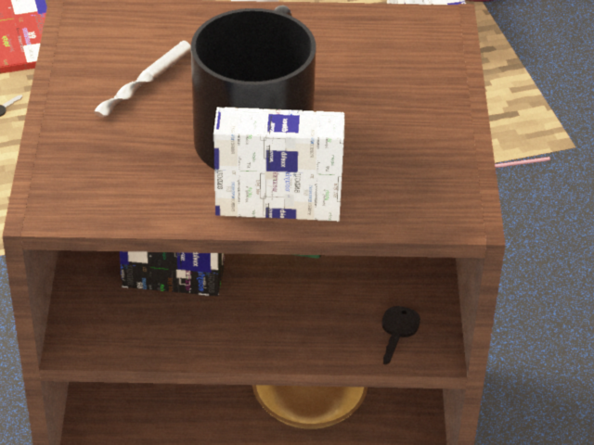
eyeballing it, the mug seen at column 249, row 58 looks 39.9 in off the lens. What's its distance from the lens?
44 in

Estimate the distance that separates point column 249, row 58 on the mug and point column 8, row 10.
33.2 in

